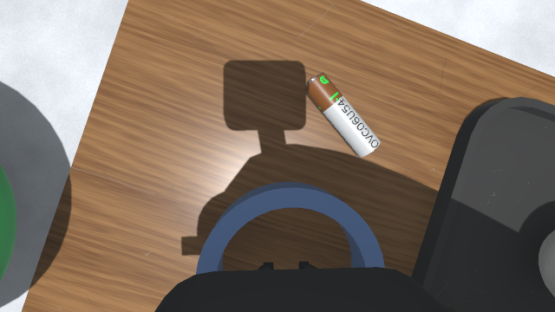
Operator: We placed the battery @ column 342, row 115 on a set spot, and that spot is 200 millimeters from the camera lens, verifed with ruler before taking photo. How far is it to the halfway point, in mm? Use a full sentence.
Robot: Going by the figure you gave, it's 100 millimeters.
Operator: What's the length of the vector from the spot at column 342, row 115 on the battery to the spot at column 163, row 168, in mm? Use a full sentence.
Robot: The segment joining the spot at column 342, row 115 on the battery and the spot at column 163, row 168 has a length of 140 millimeters.
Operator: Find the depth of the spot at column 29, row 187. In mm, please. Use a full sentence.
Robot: The spot at column 29, row 187 has a depth from the camera of 210 millimeters.
